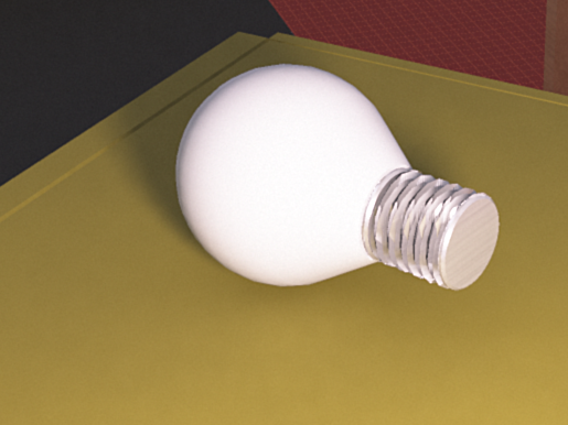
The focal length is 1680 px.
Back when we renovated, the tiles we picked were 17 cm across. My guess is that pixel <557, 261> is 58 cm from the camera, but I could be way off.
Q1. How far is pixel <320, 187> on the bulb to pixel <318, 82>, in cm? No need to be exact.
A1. Approximately 3 cm.

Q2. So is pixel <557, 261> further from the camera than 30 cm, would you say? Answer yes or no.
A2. Yes.

